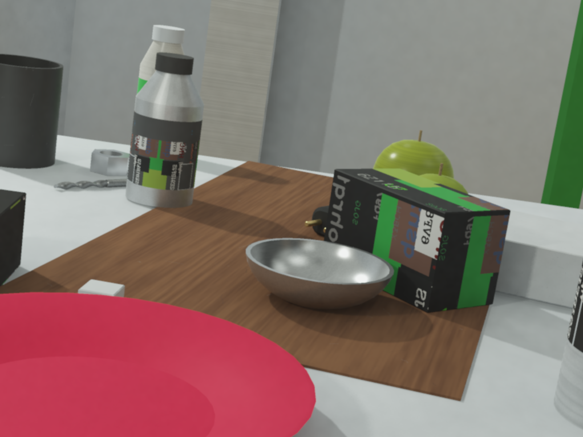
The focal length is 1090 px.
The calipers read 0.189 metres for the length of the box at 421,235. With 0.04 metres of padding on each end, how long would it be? 0.269 metres.
